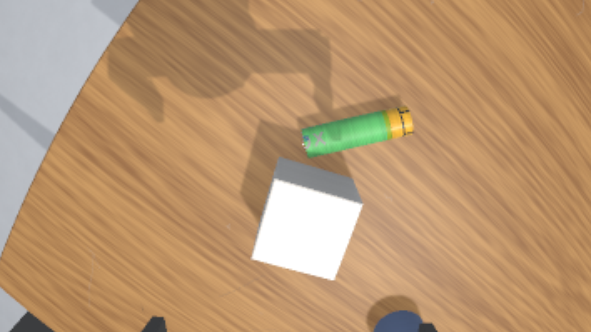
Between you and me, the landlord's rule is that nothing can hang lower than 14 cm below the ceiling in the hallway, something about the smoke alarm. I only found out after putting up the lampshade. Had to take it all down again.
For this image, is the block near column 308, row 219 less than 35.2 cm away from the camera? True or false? true
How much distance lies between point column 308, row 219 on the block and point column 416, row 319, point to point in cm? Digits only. 13.2
